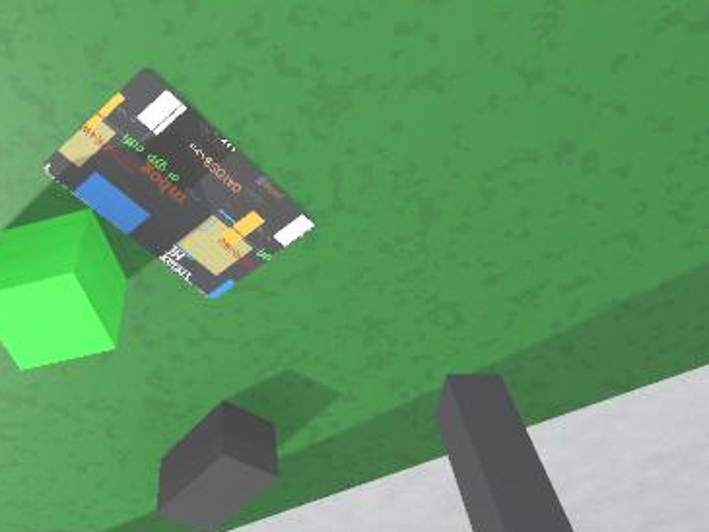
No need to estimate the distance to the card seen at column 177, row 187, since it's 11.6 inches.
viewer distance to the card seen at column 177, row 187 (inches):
11.6
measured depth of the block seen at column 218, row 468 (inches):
14.8
